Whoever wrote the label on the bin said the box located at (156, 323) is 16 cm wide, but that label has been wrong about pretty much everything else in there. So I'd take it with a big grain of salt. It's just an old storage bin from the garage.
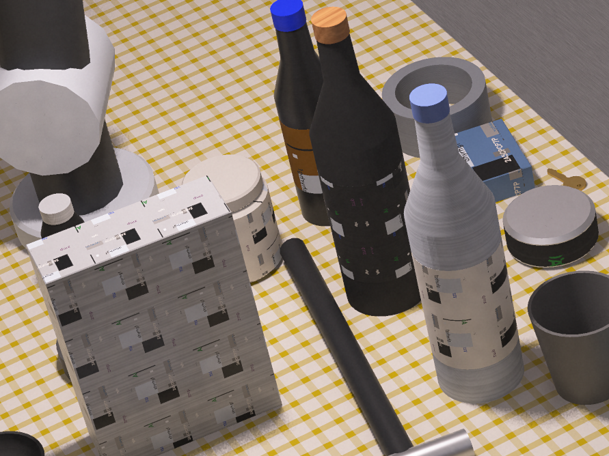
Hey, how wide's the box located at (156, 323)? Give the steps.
Distance ≈ 205.6 cm
Edges: (63, 357), (252, 293)
Span in pixels = √((252 − 63)² + (357 − 293)²) = 200 px
Focal length ≈ 2460 px
True span = distance × span in pixels ÷ focal length = 205.6 × 200 ÷ 2460 = 16.7 cm
